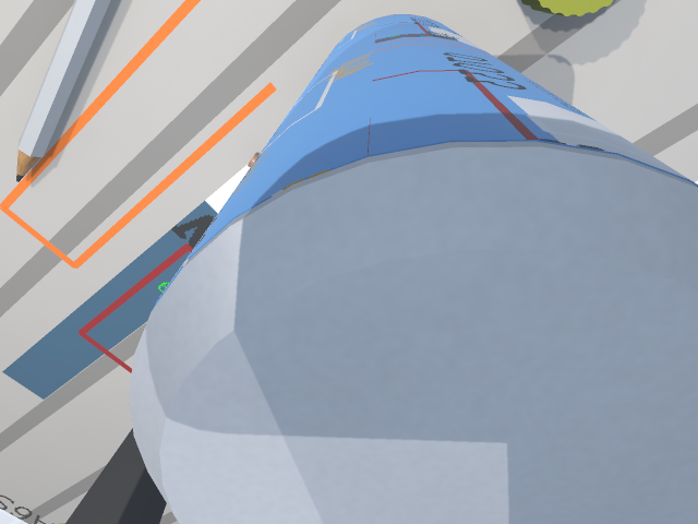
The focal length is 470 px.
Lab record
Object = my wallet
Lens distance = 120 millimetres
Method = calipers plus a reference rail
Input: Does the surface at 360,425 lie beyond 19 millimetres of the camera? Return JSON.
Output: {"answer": true}
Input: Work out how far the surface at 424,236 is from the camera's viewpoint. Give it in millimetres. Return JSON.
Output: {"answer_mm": 24}
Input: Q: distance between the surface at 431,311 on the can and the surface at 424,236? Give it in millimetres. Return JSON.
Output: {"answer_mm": 4}
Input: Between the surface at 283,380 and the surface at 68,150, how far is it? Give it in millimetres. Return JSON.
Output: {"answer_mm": 171}
